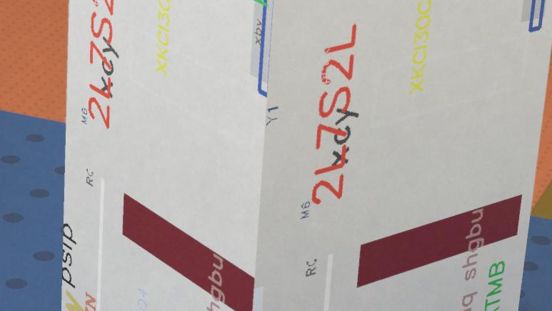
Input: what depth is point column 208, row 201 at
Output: About 394 mm from the camera.
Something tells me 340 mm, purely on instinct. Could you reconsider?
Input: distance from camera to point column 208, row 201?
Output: It's roughly 394 mm from the lens.
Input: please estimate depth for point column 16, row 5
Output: About 3174 mm.
